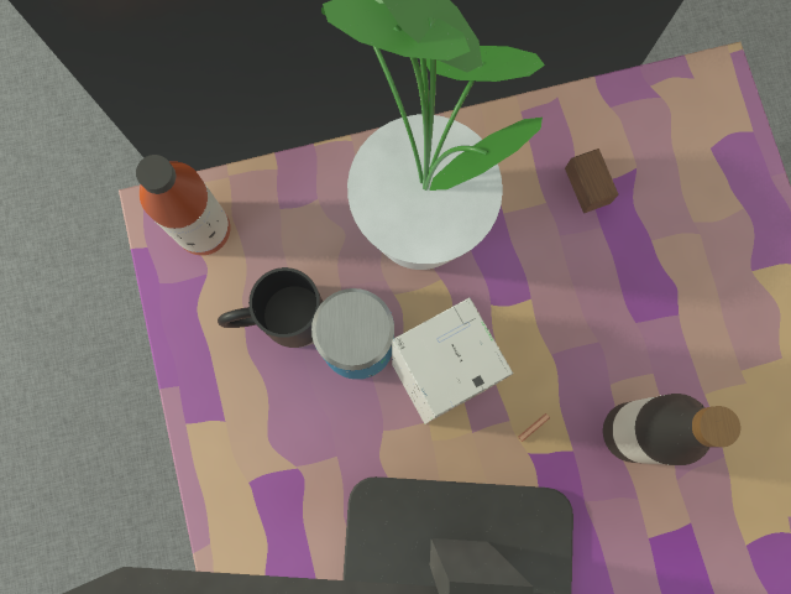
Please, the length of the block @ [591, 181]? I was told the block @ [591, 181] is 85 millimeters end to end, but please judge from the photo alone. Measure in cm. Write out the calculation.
Depth ≈ 85.9 cm
Endpoints: (580, 155), (601, 205)
Apparent size = sqrt((601 - 580)^2 + (205 - 155)^2) = 54 px
Focal length ≈ 850 px
True size = depth * apparent size / focal length = 85.9 * 54 / 850 = 5.5 cm
